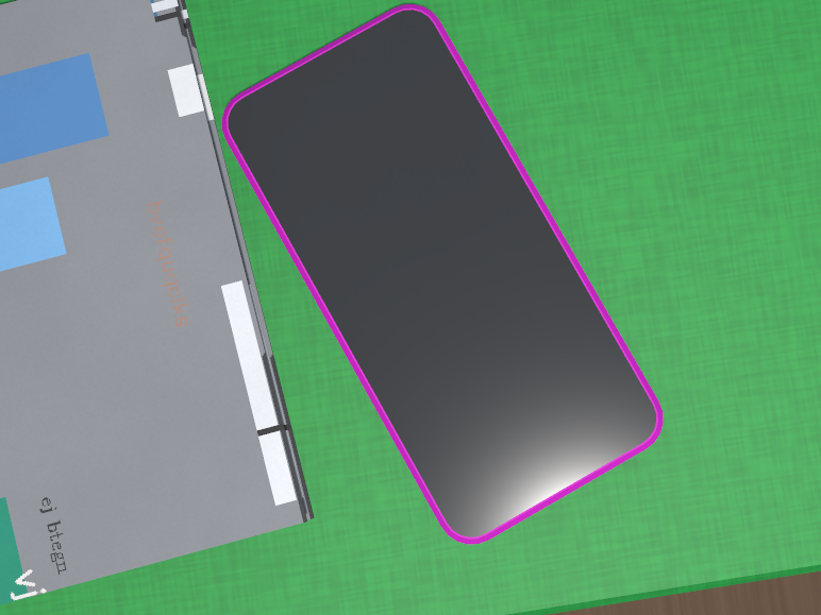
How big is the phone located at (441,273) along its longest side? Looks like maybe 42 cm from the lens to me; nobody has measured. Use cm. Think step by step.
Distance ≈ 48.4 cm
Endpoints: (318, 50), (567, 494)
Apparent size = sqrt((567 - 318)^2 + (494 - 50)^2) = 509 px
Focal length ≈ 1740 px
True size = distance * apparent size / focal length = 48.4 * 509 / 1740 = 14.2 cm
